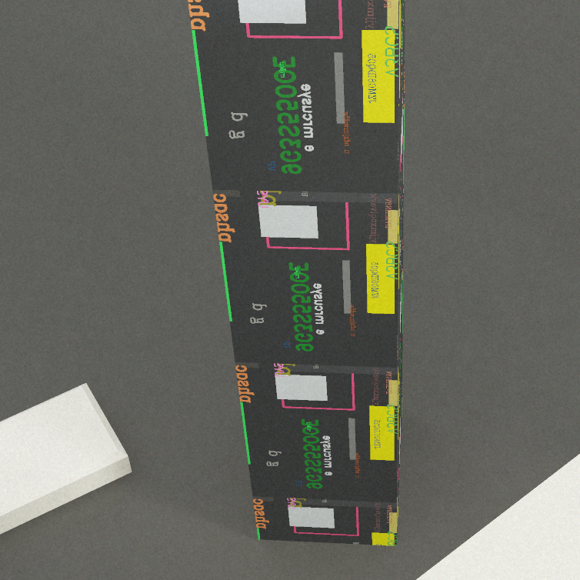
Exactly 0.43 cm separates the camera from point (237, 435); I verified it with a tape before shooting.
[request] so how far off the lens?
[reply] 0.43 cm can't be right. It looks like about 0.431 meters.
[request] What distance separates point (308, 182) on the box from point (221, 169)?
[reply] 0.018 meters
